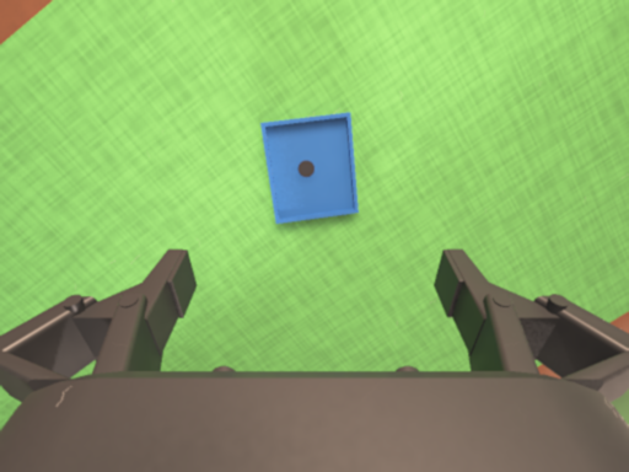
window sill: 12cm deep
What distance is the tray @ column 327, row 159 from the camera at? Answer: About 39.5cm
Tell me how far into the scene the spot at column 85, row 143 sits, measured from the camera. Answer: About 36.9cm
